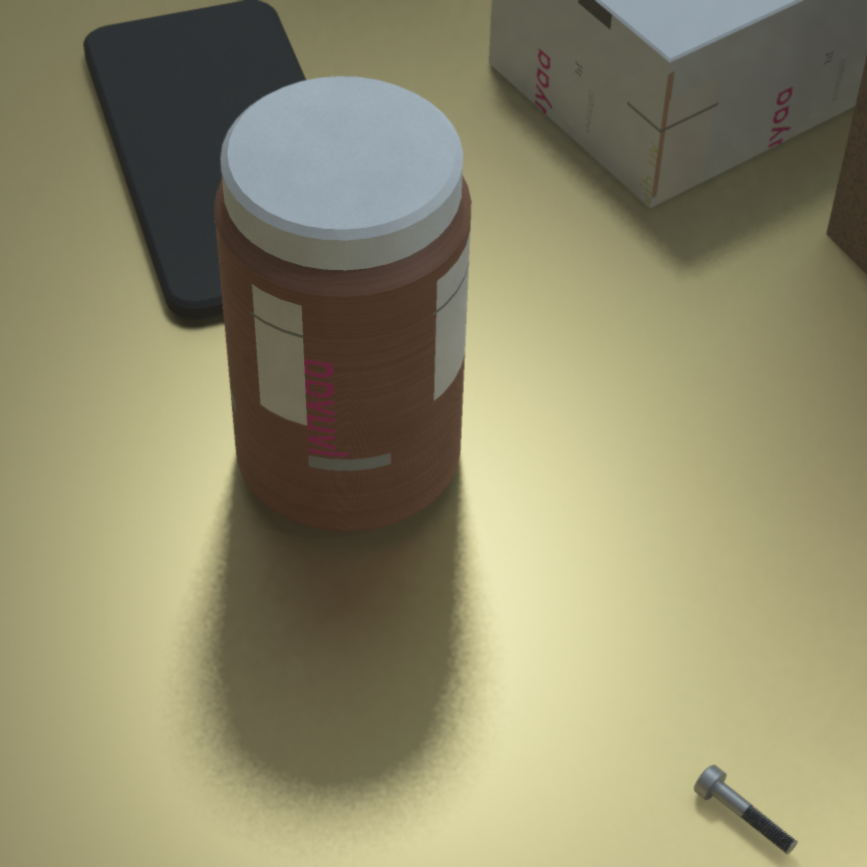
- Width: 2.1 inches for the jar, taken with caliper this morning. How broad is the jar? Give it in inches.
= 2.1
